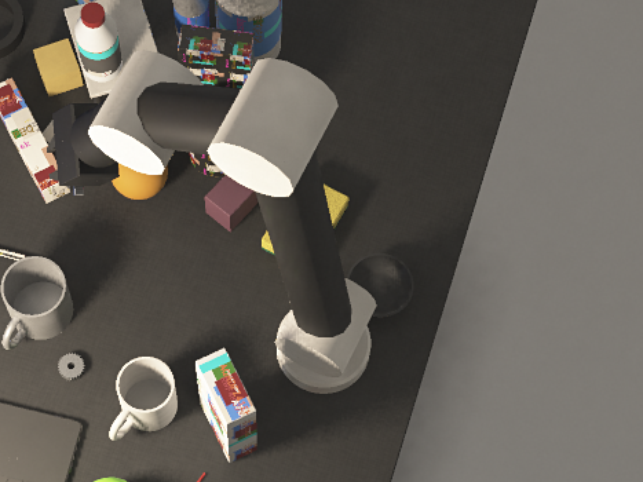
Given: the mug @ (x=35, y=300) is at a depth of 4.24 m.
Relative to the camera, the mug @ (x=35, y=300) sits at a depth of 4.24 m.
